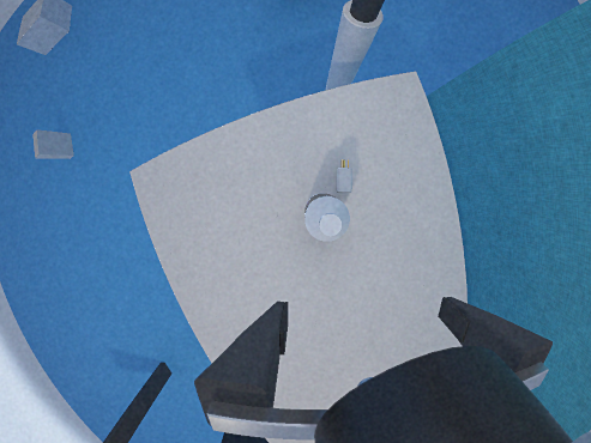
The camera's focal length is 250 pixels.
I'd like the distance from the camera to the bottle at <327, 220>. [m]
About 0.333 meters.
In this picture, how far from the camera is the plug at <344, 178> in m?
About 0.457 meters.
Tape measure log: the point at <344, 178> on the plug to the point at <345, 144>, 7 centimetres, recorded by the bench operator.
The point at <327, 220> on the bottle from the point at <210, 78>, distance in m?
About 1.331 meters.
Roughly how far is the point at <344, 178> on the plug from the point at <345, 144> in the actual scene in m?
0.07 meters.
